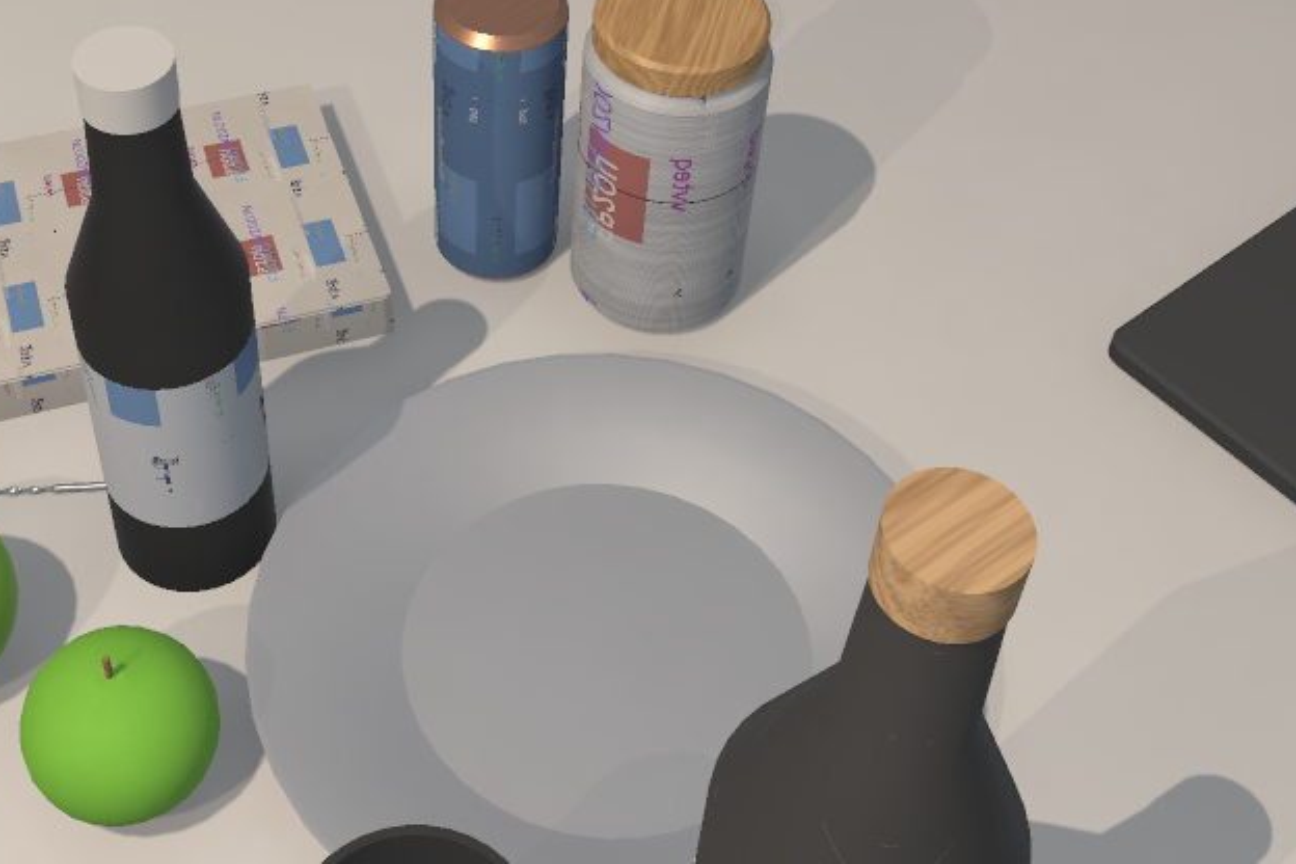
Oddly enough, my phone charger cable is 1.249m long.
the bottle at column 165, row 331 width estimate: 0.058m
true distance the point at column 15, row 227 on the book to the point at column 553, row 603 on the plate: 0.284m
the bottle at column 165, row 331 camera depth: 0.616m
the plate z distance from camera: 0.711m
